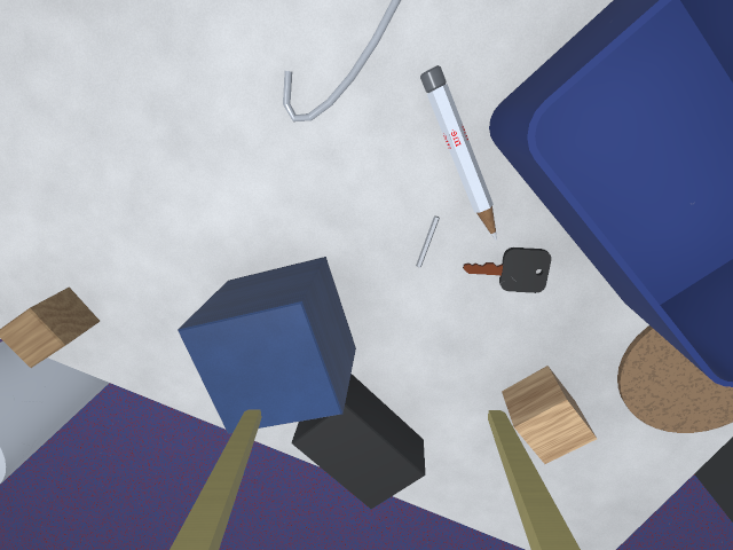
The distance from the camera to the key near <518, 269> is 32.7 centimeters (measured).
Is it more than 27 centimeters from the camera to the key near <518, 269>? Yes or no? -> Yes.
